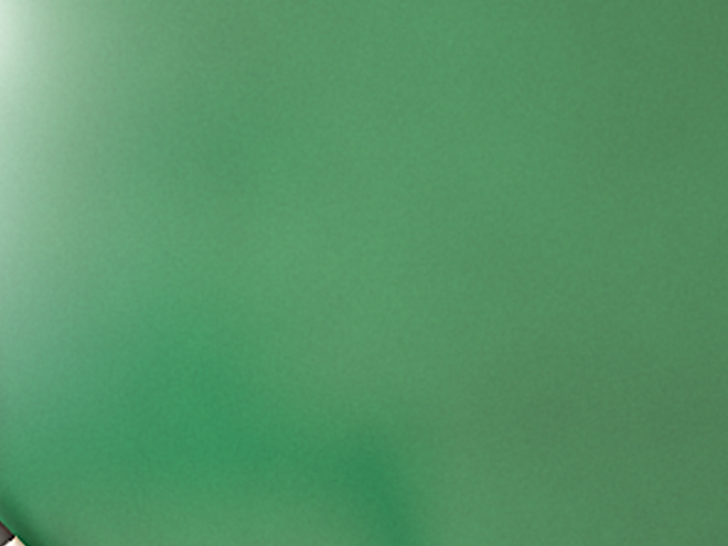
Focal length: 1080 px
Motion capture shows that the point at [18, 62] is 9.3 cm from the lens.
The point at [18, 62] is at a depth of 9.3 cm.
